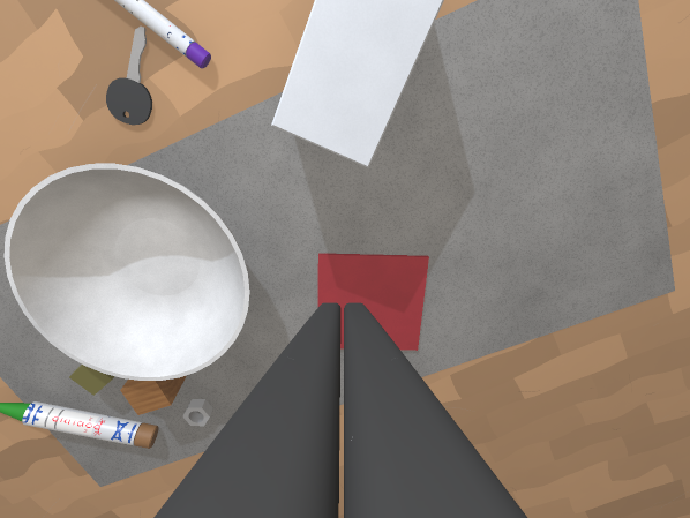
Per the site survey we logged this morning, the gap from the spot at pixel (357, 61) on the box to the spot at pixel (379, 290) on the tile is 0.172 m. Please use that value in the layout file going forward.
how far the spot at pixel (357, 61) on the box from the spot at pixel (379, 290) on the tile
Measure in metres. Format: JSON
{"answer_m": 0.172}
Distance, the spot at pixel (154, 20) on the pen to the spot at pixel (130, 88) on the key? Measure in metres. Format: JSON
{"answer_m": 0.044}
